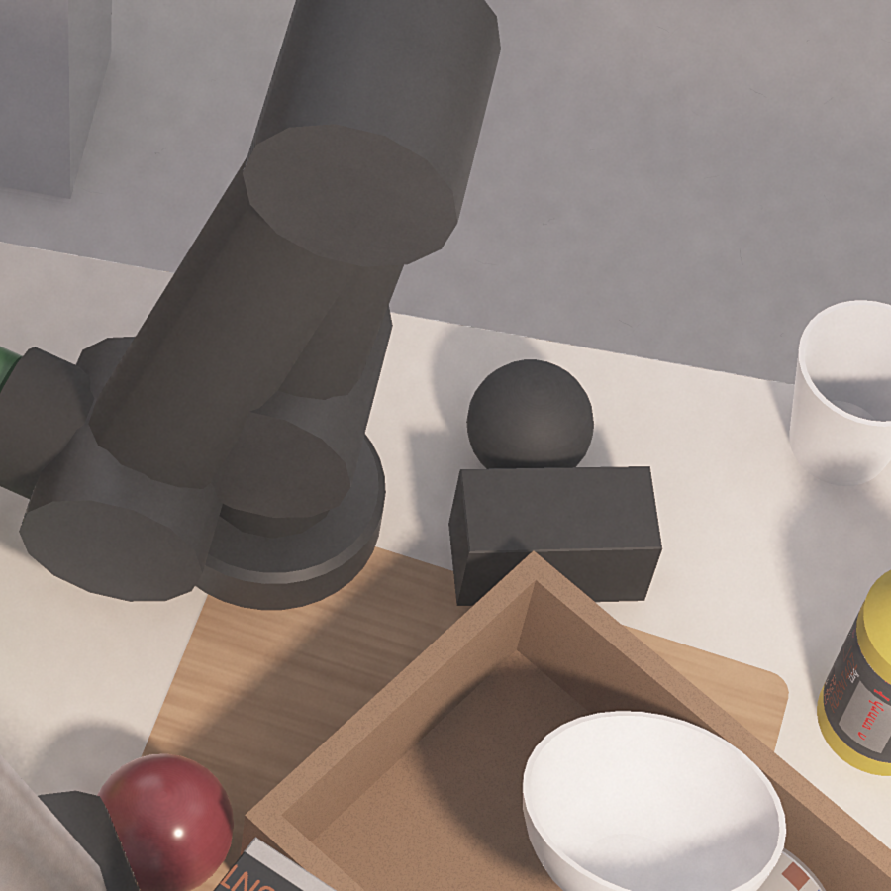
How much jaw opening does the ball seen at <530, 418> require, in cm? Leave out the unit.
6

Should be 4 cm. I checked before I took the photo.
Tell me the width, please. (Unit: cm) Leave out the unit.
4

